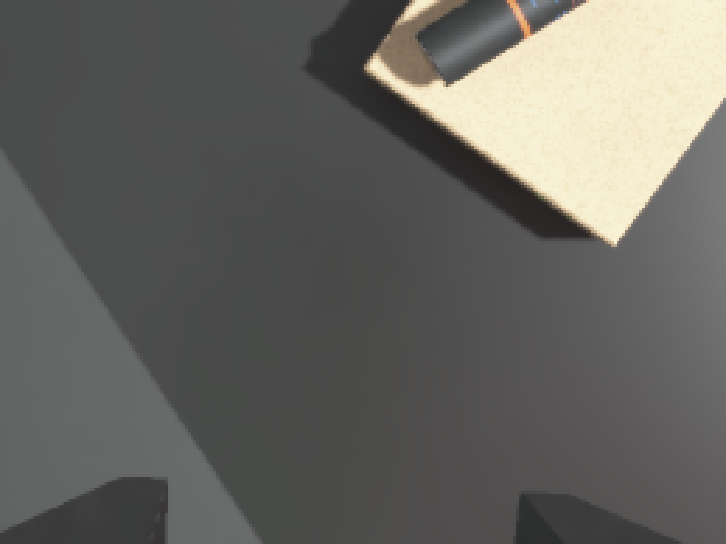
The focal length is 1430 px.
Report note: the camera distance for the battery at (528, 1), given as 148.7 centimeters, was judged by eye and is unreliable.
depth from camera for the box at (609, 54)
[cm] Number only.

33.3

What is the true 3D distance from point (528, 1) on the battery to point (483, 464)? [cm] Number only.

11.7

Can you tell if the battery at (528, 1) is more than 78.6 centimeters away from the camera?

no

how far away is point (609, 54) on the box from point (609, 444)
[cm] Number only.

9.7

